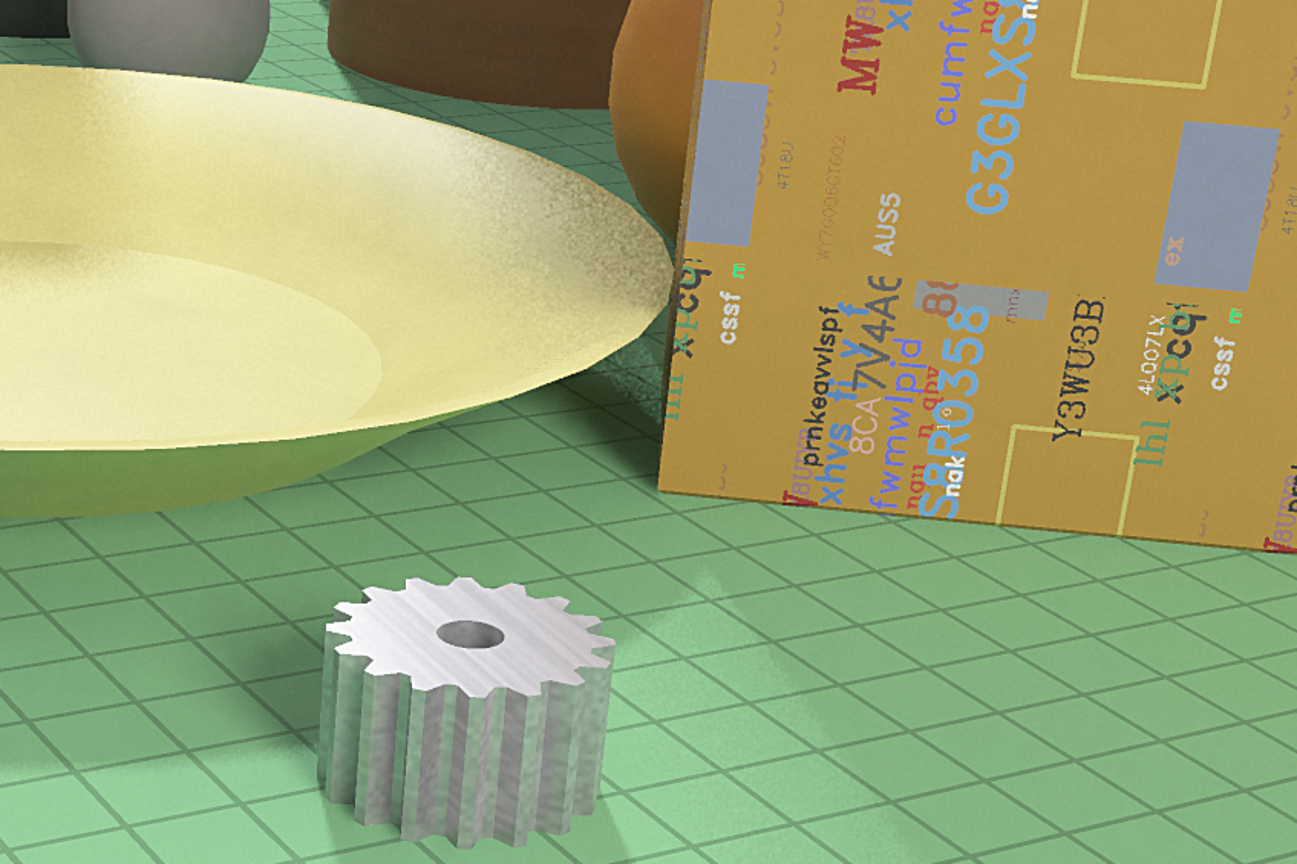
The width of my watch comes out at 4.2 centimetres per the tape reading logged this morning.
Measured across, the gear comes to 3 centimetres.
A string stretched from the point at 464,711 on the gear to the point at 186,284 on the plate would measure 17.7 centimetres.
